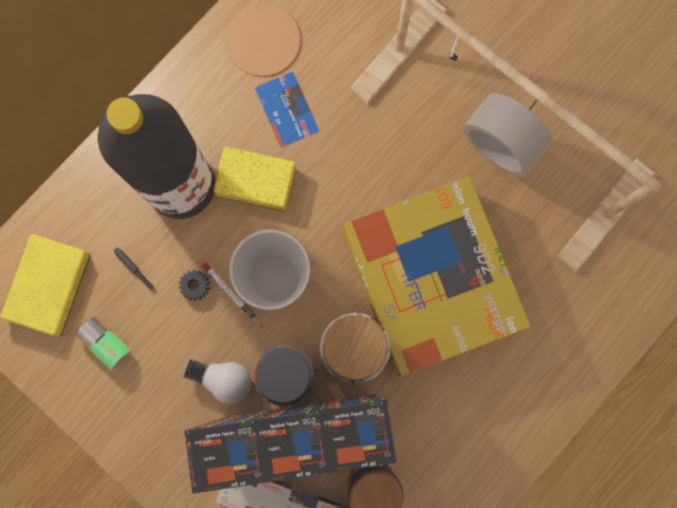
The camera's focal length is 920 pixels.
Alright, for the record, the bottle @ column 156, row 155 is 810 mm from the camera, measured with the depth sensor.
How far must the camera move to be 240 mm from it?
It works out to 570 mm.
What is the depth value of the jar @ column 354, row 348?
903 mm from the camera.
